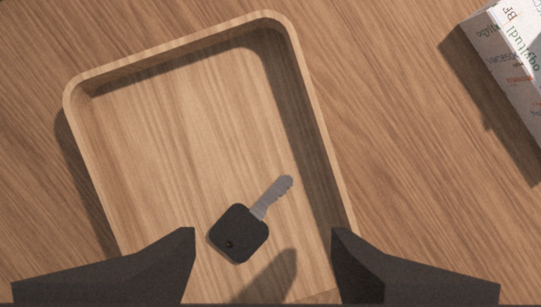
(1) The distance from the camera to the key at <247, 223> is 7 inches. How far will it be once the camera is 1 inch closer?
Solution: 6 inches.
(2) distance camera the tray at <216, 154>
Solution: 7 inches.
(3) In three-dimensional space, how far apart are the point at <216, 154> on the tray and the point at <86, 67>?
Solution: 3.1 inches.
